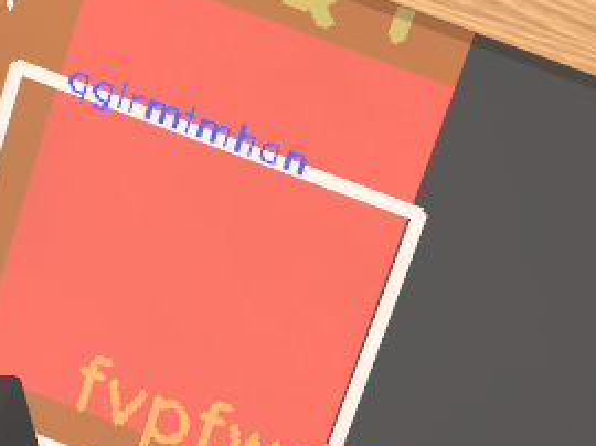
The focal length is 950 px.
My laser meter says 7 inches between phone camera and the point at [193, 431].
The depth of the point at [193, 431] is 7 inches.
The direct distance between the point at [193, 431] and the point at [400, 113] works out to 2.7 inches.
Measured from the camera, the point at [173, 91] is 6.5 inches away.
